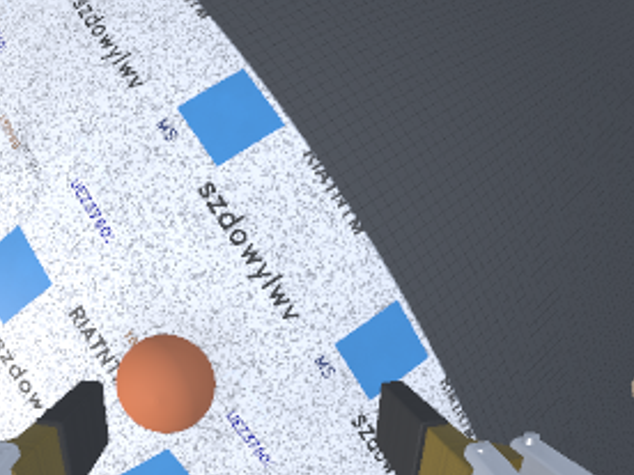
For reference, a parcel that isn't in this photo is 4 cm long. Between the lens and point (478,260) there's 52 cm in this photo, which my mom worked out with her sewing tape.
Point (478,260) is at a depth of 52 cm.
